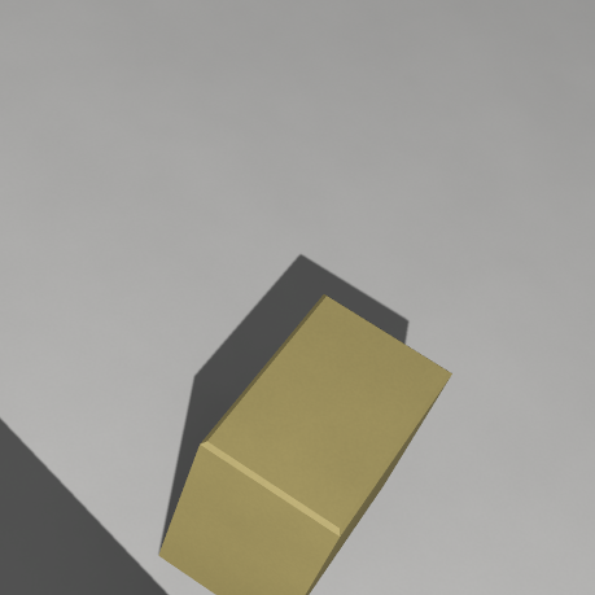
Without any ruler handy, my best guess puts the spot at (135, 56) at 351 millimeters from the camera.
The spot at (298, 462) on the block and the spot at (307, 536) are 16 millimeters apart.
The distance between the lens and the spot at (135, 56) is 432 millimeters.
